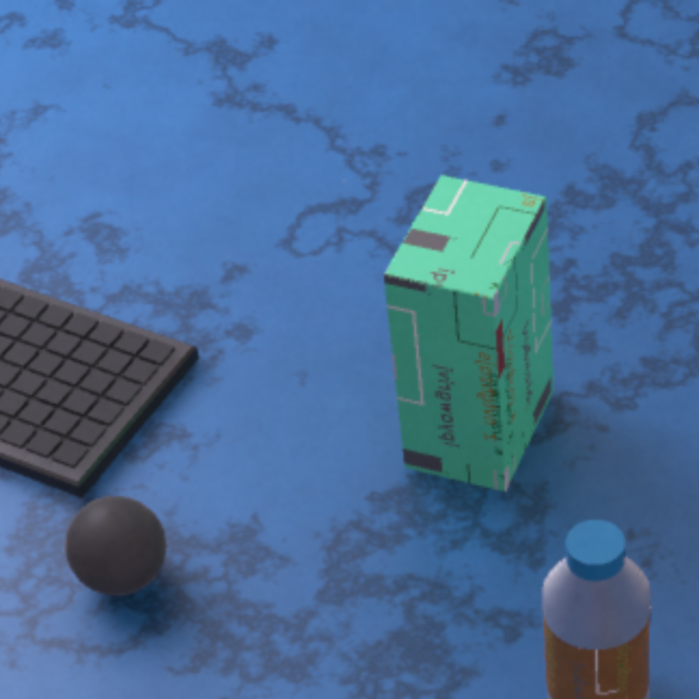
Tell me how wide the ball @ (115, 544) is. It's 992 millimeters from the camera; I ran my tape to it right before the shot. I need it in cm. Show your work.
Depth = 99.2 cm, as given
Opposite edges: (65, 545), (165, 545)
Size in the image = 165 - 65 = 100 px
Focal length ≈ 2290 px
Real size = depth × size in the image / focal length = 99.2 × 100 / 2290 = 4.3 cm
